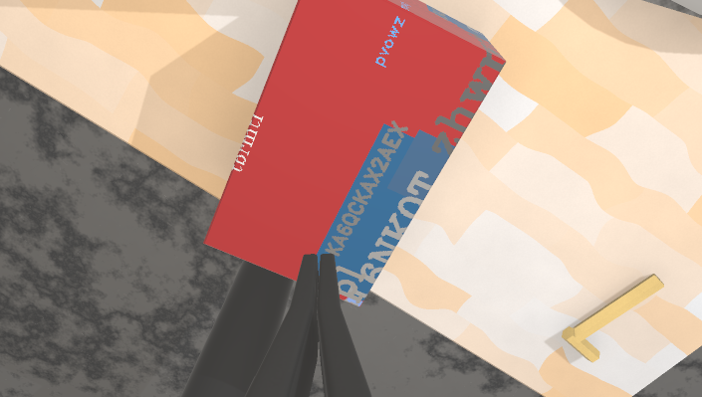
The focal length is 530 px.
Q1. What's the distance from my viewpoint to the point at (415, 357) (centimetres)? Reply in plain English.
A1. The camera sees the point at (415, 357) at a depth of 125.8 cm.

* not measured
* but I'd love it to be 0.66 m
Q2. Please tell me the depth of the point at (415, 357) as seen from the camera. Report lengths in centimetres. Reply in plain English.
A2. The distance from the camera to the point at (415, 357) is 125.8 cm.

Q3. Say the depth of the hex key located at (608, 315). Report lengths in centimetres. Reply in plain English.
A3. The distance from the camera to the hex key located at (608, 315) is 28.2 cm.

